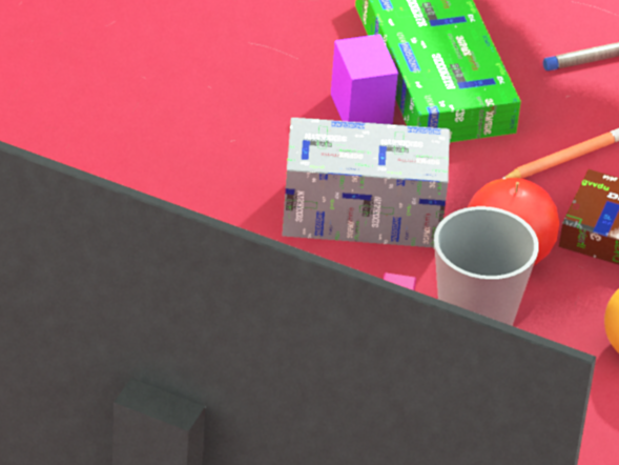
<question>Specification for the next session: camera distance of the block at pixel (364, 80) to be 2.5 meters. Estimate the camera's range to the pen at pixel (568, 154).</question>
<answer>2.6 meters</answer>
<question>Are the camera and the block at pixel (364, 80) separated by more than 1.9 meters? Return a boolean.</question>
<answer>true</answer>
